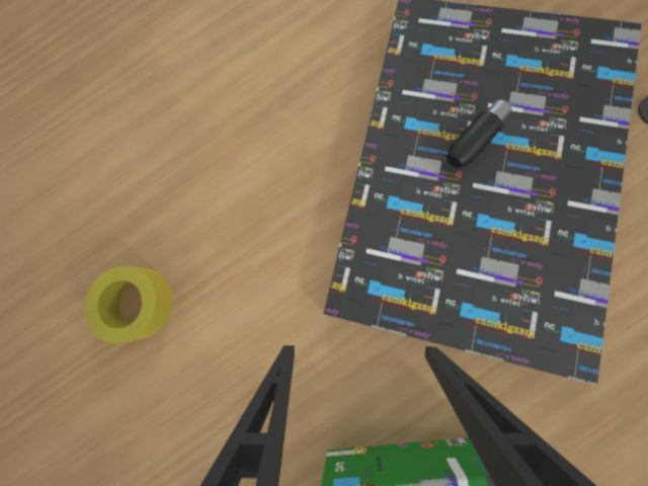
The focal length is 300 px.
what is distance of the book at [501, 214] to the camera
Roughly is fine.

19 cm.

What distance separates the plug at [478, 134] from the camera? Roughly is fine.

18 cm.

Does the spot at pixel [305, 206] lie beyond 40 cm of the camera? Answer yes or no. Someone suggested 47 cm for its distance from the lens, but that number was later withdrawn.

No.

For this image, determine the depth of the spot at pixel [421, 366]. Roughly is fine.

20 cm.

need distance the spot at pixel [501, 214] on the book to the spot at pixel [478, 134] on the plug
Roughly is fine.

5 cm.

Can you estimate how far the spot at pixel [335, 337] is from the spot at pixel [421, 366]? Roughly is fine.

6 cm.

